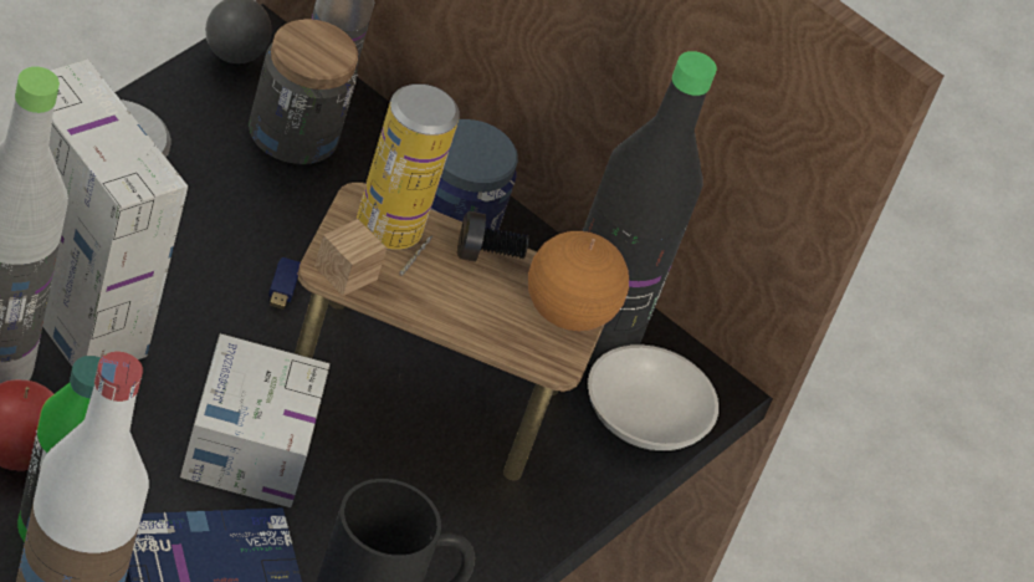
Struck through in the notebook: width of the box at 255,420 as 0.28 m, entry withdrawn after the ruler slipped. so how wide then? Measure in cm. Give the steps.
Depth ≈ 266.2 cm
Endpoints: (200, 405), (311, 436)
Size in the image = √((311 - 200)² + (436 - 405)²) = 115 px
Focal length ≈ 3500 px
Real size = depth × size in the image / focal length = 266.2 × 115 / 3500 = 8.7 cm
